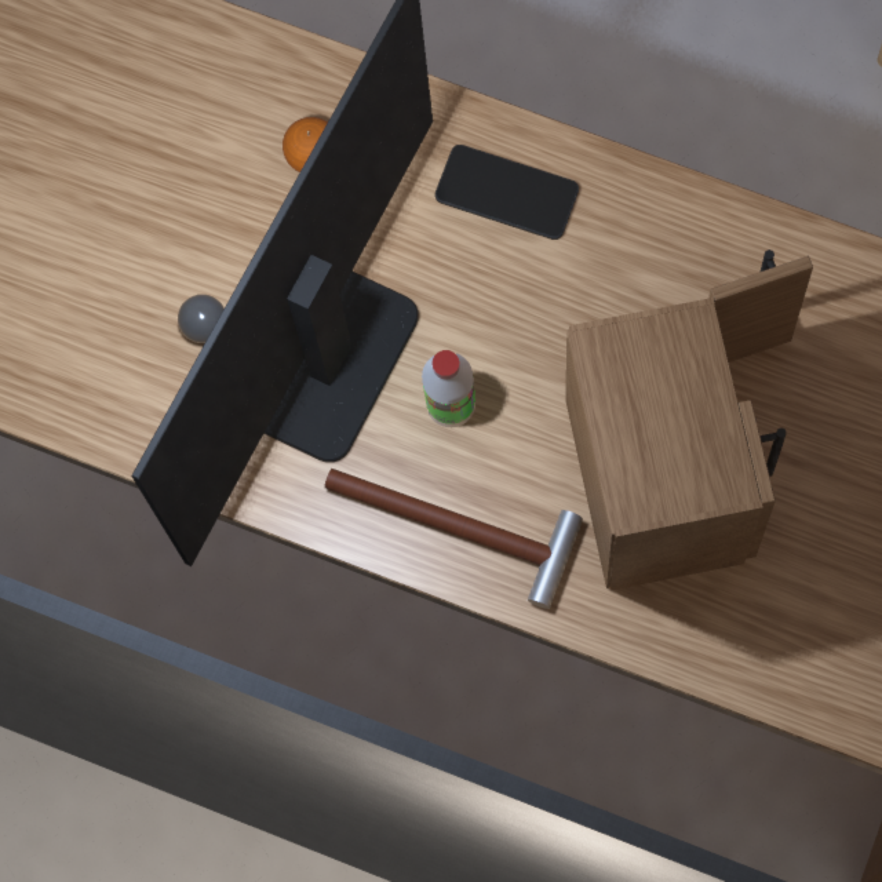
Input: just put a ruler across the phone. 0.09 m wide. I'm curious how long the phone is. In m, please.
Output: 0.19 m
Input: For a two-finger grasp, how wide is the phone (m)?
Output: 0.09 m
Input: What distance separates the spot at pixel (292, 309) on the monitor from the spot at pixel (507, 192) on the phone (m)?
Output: 0.48 m
